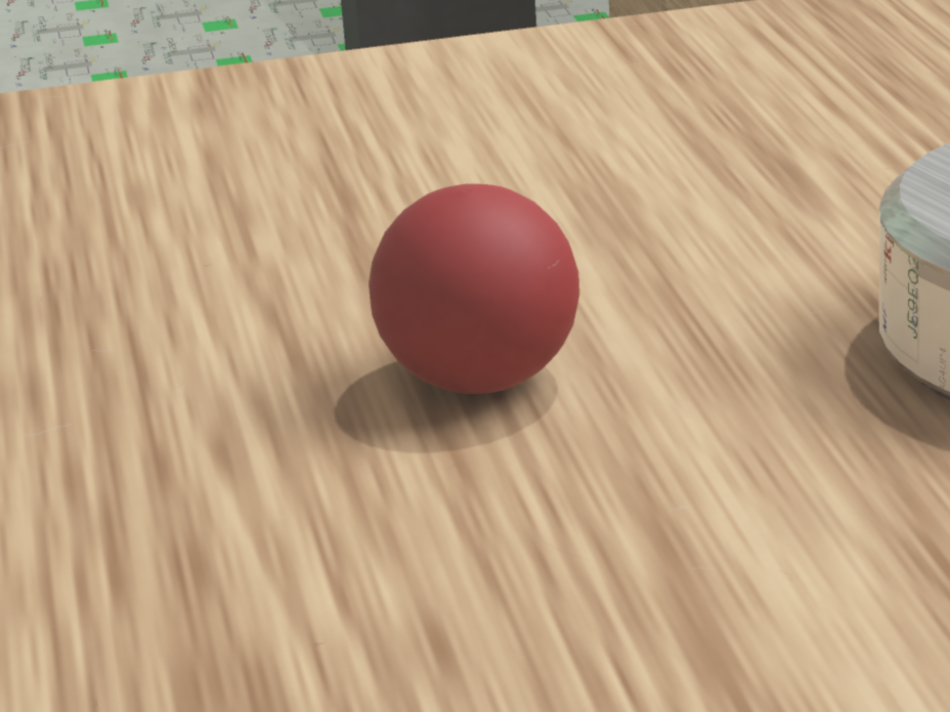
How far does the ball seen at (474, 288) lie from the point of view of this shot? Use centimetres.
47.4 cm.

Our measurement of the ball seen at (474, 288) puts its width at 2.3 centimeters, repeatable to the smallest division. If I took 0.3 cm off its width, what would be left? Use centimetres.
2 cm.

